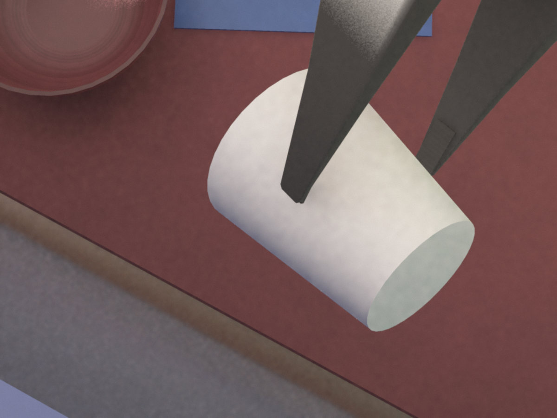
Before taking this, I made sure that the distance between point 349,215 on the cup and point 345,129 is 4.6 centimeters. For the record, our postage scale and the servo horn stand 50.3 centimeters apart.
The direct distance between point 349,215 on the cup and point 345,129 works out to 4.6 centimeters.
